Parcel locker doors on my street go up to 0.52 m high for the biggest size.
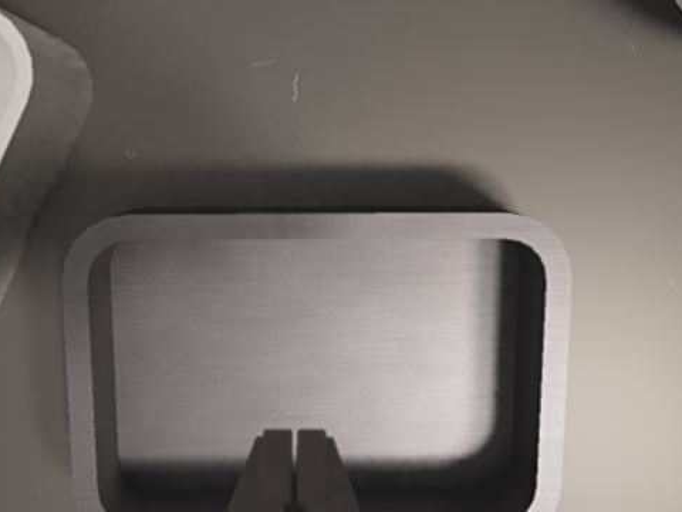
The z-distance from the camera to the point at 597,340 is 0.245 m.
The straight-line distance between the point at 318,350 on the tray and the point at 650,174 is 0.122 m.
